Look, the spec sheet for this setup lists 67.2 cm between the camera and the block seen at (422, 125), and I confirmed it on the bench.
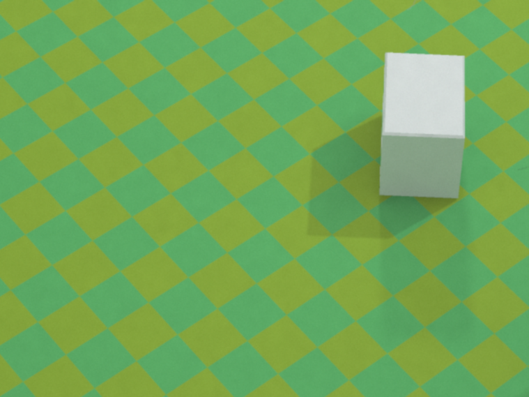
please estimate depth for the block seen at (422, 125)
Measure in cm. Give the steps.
Depth = 67.2 cm (as stated)
Answer: 67.2 cm
